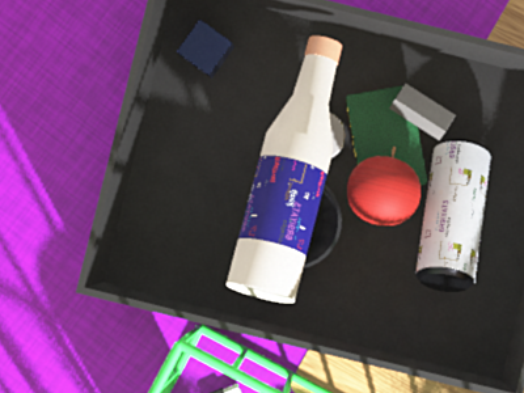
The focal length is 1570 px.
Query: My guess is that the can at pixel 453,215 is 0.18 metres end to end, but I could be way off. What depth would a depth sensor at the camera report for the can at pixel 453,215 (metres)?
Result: About 1.41 metres.
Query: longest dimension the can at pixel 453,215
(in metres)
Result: About 0.14 metres.
